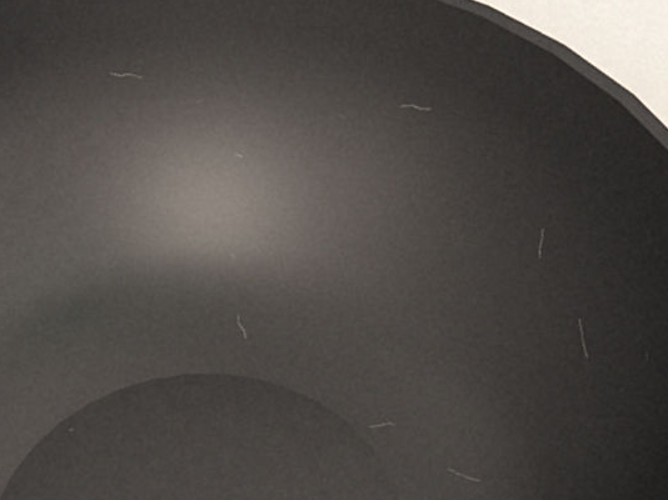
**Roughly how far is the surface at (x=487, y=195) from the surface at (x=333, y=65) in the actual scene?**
The distance is about 3.6 centimeters.

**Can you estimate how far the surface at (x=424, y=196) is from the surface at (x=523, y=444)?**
4.8 centimeters

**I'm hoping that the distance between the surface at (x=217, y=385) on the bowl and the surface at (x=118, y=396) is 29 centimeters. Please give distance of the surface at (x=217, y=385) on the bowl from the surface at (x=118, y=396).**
The distance is about 1.8 centimeters.

